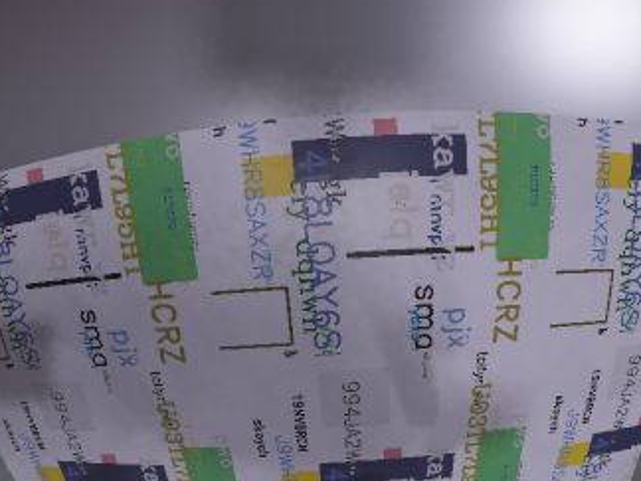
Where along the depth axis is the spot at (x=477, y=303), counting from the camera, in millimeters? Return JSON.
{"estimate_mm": 146}

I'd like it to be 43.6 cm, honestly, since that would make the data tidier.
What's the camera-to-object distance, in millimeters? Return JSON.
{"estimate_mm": 146}

